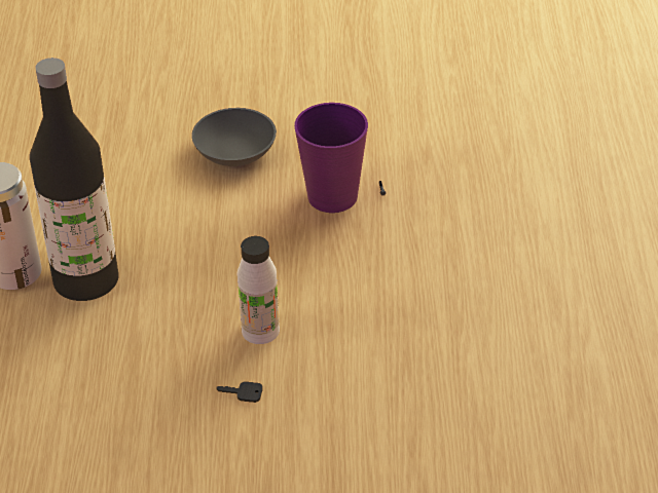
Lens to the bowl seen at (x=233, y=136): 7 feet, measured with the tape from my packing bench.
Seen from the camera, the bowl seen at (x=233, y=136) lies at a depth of 7 feet.
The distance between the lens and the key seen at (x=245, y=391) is 6 feet.
